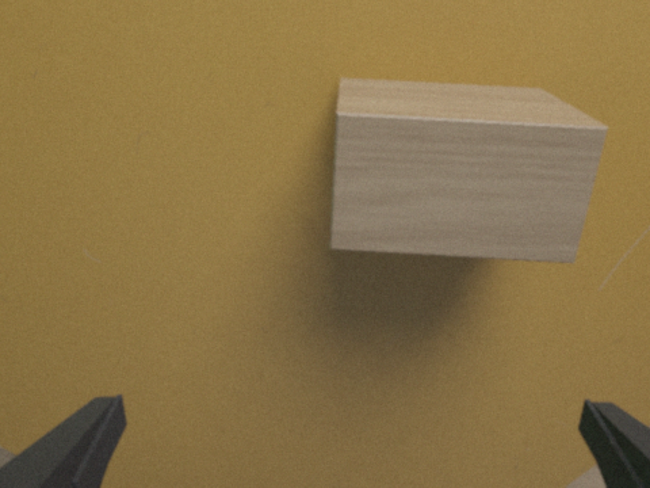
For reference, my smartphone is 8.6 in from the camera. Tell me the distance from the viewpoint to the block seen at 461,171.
About 5.4 in.

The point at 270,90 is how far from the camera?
About 7.2 in.

